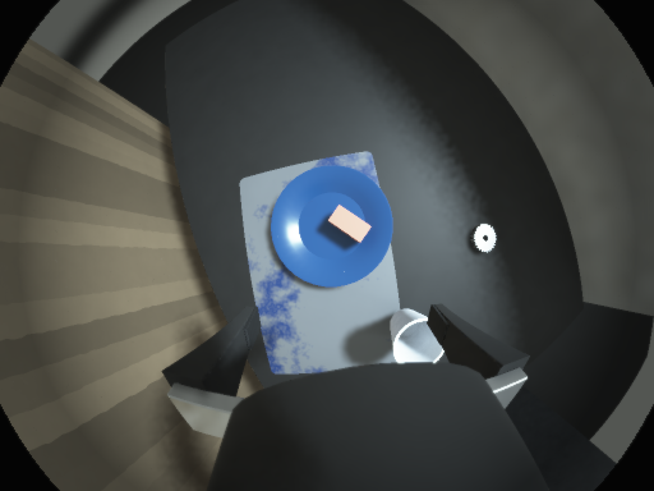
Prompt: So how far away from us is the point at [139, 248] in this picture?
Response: 48.5 cm

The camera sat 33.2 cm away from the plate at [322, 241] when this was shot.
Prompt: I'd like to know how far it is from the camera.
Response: 33.2 cm

